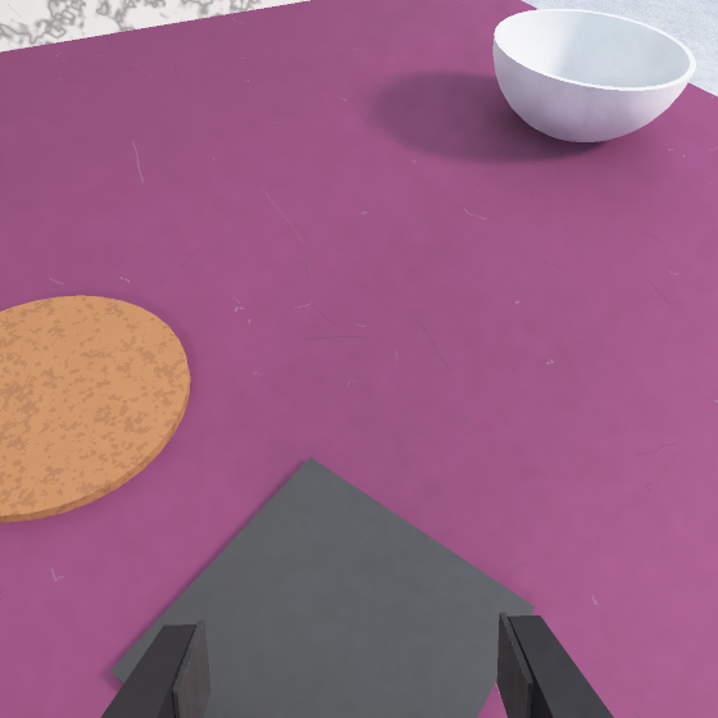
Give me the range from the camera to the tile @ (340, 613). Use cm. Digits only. 16
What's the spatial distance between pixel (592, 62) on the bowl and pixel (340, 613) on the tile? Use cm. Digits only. 35
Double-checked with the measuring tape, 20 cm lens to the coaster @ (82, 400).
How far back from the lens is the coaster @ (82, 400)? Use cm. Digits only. 20
